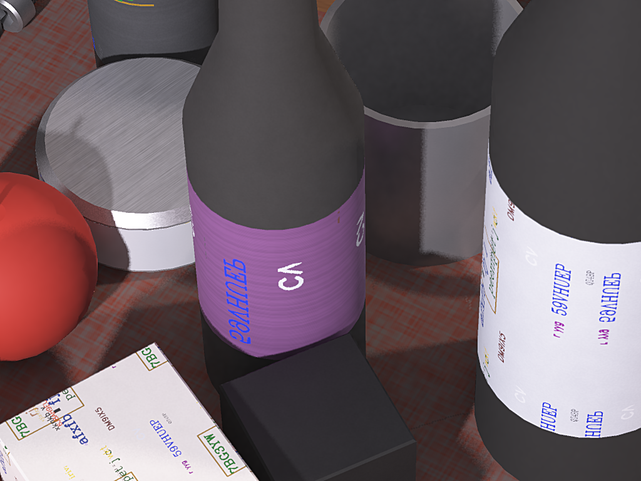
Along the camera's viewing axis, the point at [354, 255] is 87 cm out.
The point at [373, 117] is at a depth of 90 cm.
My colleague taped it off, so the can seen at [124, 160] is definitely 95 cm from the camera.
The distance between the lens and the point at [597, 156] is 75 cm.
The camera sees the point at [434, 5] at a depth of 96 cm.
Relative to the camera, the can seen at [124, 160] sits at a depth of 95 cm.
